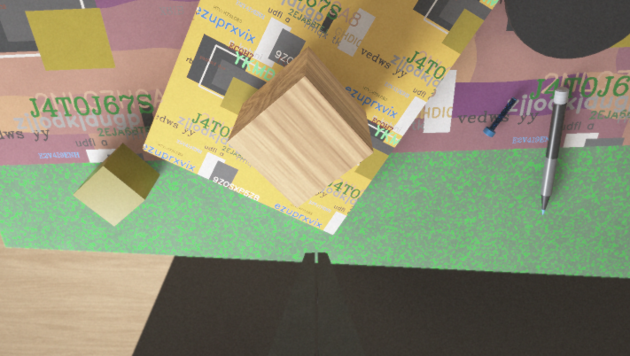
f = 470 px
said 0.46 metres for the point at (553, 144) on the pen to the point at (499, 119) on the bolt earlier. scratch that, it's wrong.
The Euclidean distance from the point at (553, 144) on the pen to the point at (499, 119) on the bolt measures 0.04 metres.
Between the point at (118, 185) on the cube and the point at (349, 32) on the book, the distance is 0.17 metres.
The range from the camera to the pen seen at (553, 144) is 0.31 metres.
